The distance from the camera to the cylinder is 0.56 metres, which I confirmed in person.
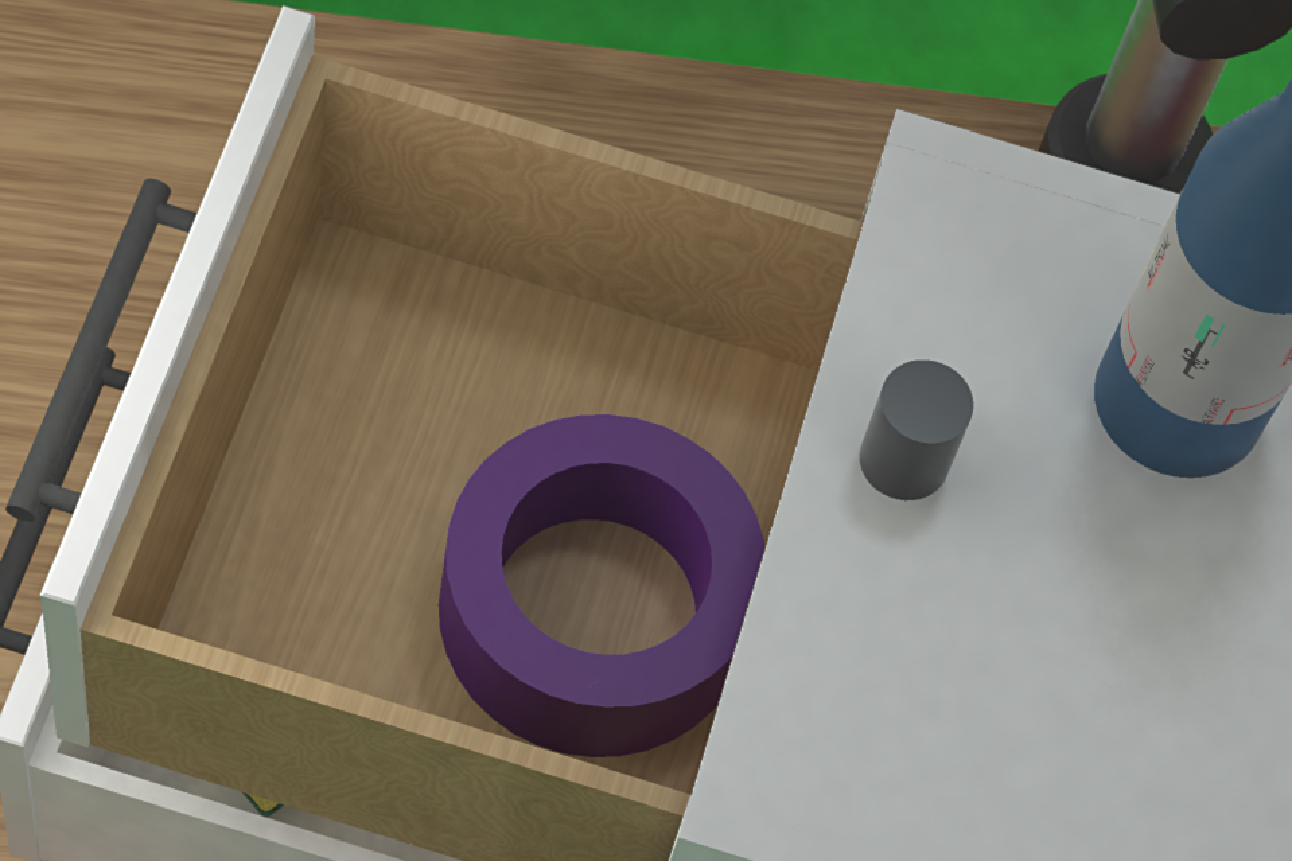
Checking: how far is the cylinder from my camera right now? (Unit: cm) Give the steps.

Depth ≈ 56.0 cm, as given
Answer: 56.0 cm
